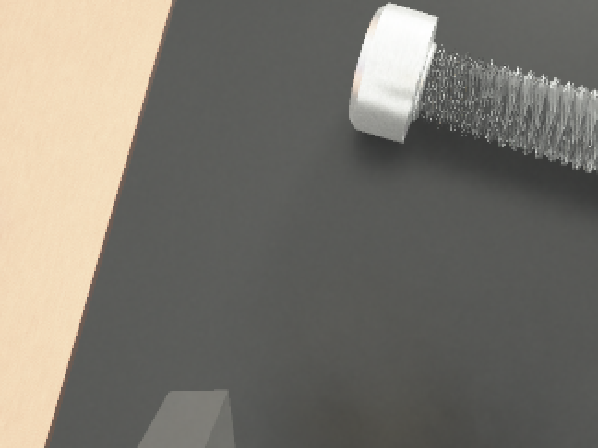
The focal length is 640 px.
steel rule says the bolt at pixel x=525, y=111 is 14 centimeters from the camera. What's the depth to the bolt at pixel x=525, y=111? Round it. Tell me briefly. It's 14 centimeters away.
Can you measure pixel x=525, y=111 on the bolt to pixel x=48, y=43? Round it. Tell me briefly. 82 centimeters
